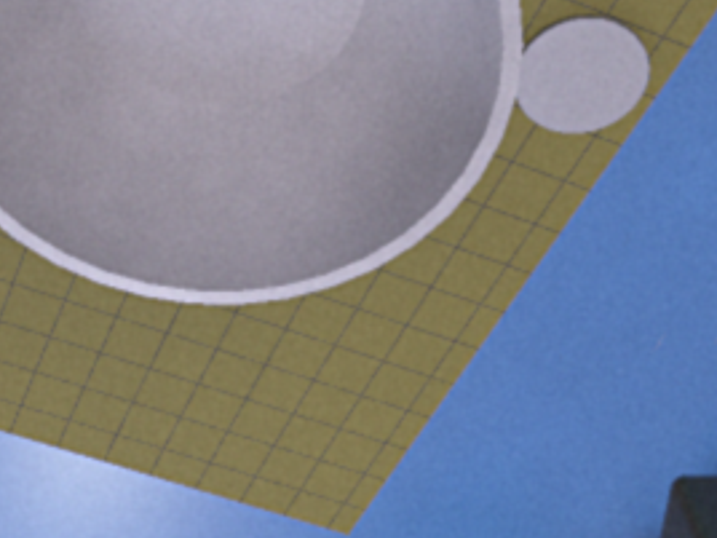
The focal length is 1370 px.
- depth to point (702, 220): 29.6 centimeters
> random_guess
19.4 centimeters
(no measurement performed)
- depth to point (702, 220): 29.6 centimeters
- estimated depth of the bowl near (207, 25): 25.8 centimeters
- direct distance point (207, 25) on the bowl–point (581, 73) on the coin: 7.3 centimeters
